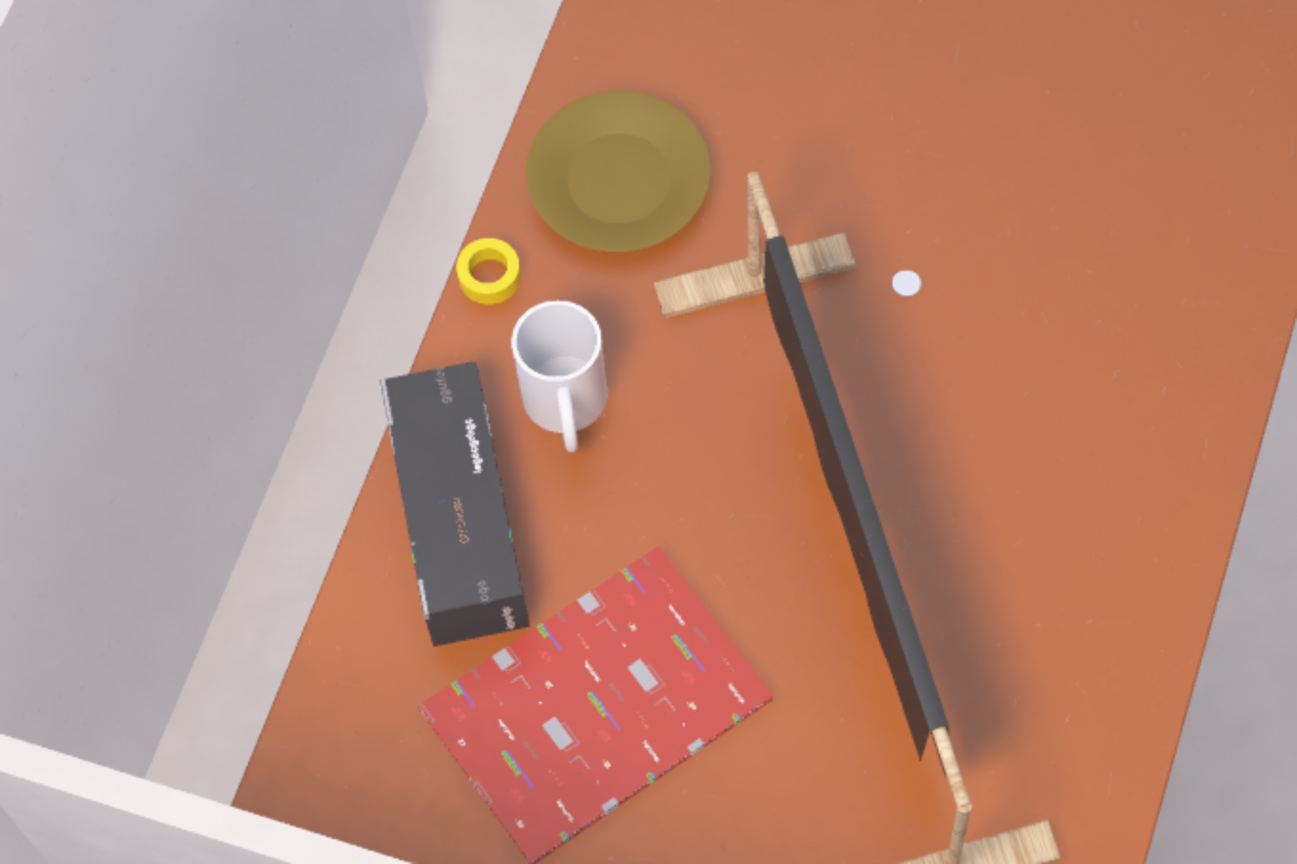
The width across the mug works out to 0.07 m.
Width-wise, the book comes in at 0.15 m.
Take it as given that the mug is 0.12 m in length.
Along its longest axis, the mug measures 0.12 m.
